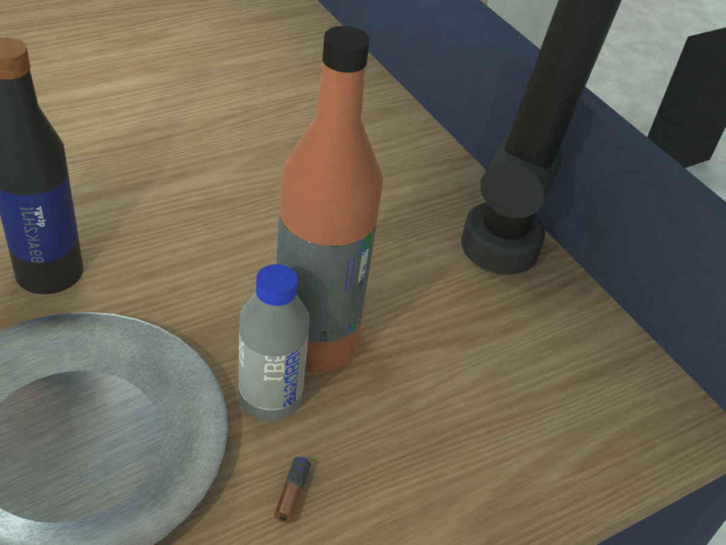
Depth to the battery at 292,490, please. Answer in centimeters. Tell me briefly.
Somewhere near 66.4 cm.
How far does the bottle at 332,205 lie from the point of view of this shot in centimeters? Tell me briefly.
I'd estimate 63.3 cm.
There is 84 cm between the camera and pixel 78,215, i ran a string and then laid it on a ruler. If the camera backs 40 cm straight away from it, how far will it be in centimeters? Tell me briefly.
That would be 124 cm.
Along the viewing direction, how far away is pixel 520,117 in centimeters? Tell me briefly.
It's 75.2 cm away.
